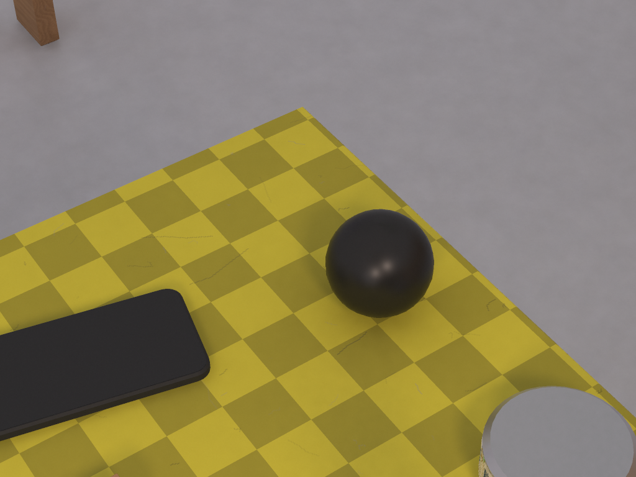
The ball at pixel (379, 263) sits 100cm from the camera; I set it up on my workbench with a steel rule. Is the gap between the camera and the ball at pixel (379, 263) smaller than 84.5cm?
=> No.
